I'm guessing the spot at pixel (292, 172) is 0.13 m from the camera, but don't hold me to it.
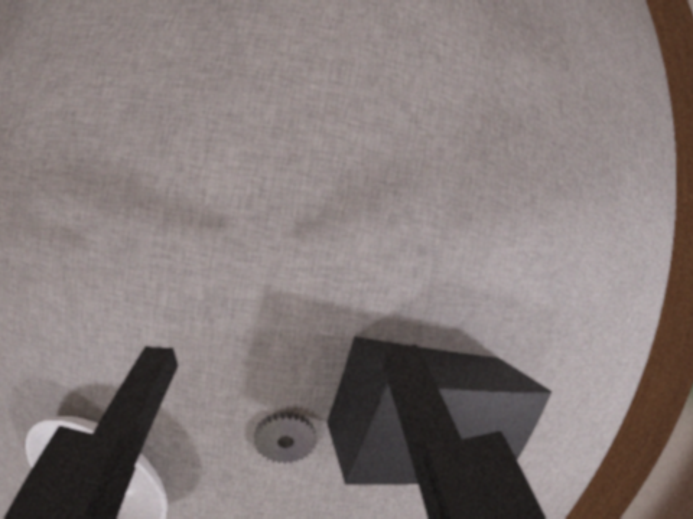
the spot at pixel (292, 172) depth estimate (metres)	0.18
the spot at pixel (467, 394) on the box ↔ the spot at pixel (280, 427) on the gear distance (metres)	0.12
